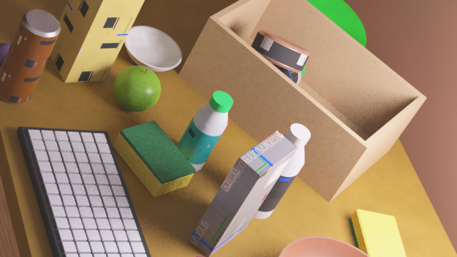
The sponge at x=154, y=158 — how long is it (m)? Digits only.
0.11

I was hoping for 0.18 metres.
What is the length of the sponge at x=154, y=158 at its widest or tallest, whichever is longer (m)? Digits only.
0.11

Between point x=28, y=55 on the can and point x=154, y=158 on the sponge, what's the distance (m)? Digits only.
0.22

